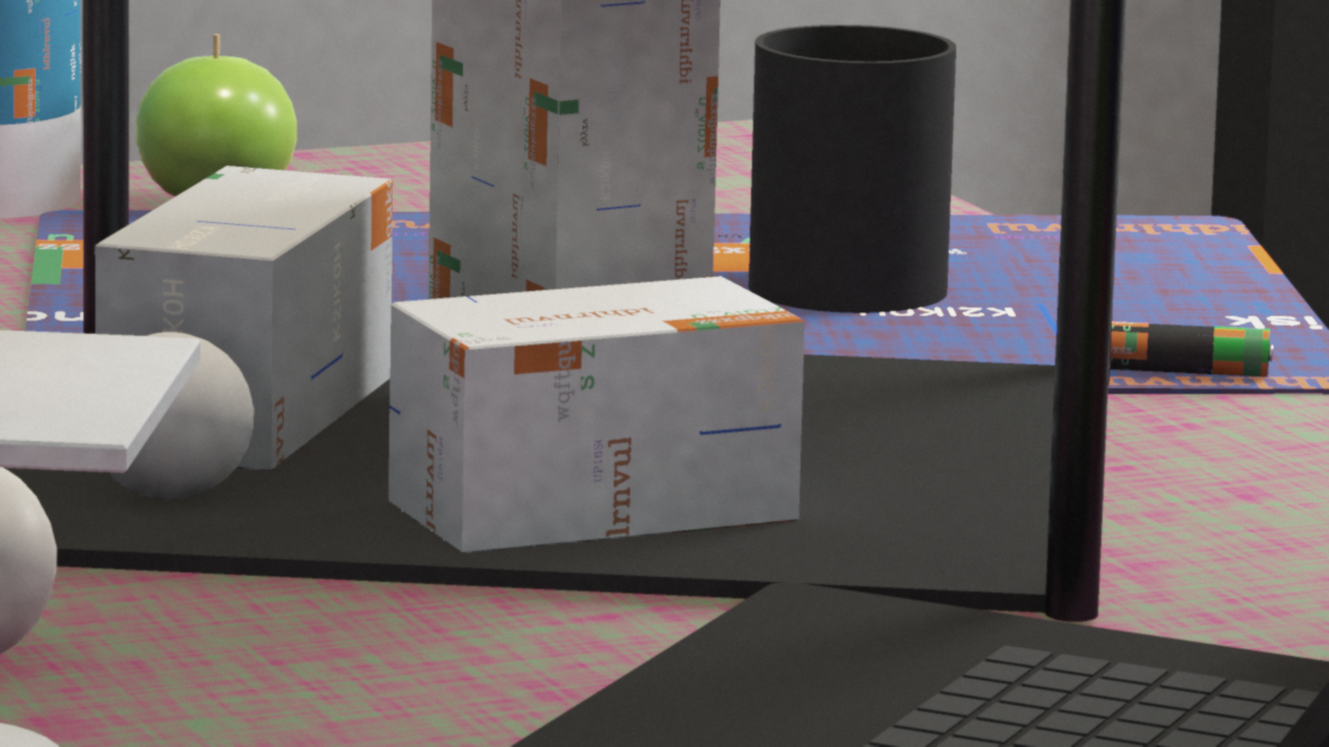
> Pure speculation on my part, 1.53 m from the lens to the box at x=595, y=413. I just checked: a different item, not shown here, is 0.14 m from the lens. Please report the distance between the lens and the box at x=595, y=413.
Approximately 1.88 m.
